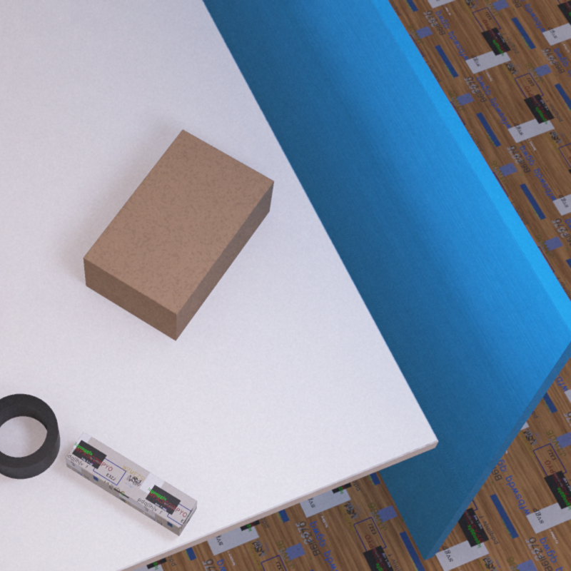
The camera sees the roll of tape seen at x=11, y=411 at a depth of 6.4 ft.
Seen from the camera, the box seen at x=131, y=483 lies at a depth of 6.2 ft.
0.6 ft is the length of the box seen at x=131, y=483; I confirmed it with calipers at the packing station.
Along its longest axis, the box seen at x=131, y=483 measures 0.6 ft.
